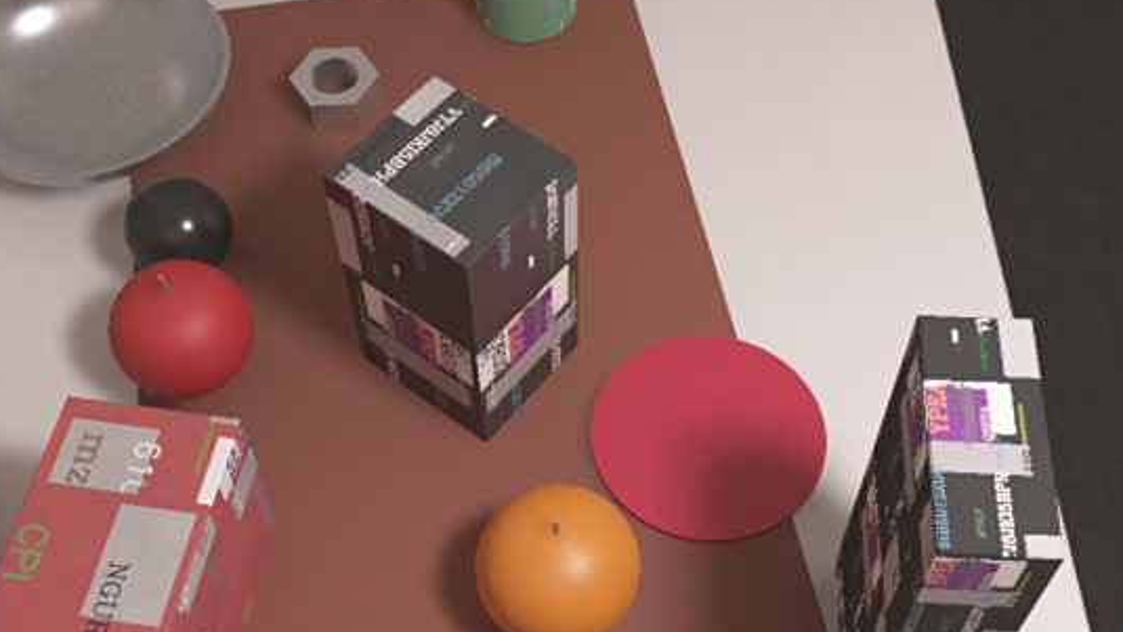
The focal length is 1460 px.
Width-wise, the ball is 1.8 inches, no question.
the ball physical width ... 1.8 inches
